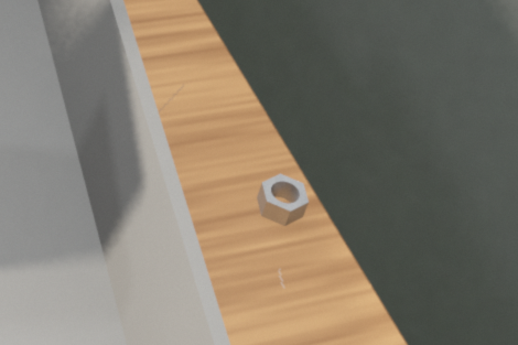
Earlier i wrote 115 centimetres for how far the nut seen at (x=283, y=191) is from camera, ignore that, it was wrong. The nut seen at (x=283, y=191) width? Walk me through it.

Distance from the camera: about 56.9 cm
Edge pixels: (259, 189), (304, 209)
Size in the image = sqrt((304 - 259)^2 + (209 - 189)^2) = 49 px
Focal length: about 1560 px
Physical size = distance from the camera * size in the image / focal length = 56.9 * 49 / 1560 = 1.8 cm
